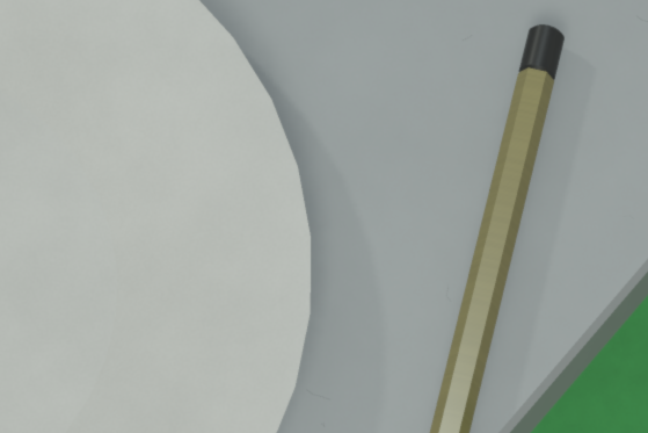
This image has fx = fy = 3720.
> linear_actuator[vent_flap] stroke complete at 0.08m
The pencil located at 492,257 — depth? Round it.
1.04m
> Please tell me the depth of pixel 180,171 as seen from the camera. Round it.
1.05m
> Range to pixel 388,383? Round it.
1.03m
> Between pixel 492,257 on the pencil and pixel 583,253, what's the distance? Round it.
0.03m
